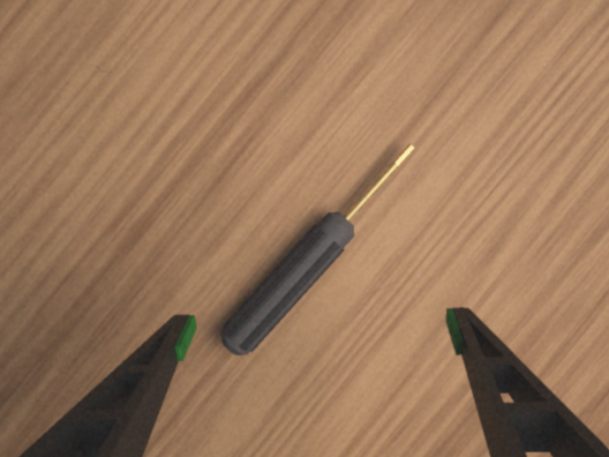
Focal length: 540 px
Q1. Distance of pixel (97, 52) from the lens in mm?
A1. 213 mm

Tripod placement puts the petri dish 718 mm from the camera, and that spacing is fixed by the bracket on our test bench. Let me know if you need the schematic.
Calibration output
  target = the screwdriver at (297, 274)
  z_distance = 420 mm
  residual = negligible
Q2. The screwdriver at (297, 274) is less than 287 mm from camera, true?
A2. no

